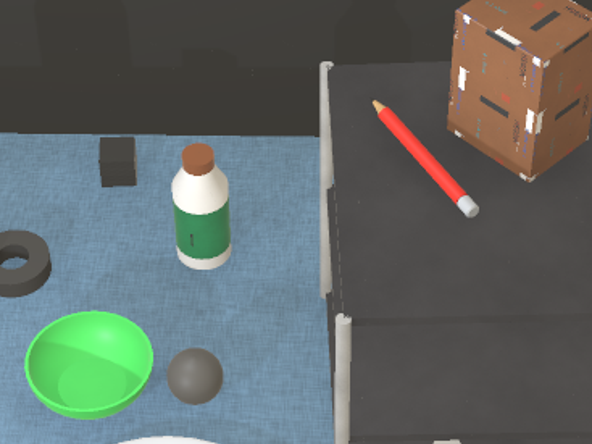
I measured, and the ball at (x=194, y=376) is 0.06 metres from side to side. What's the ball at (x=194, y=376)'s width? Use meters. 0.06 metres.
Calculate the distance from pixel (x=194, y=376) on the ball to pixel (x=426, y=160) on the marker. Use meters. 0.38 metres.
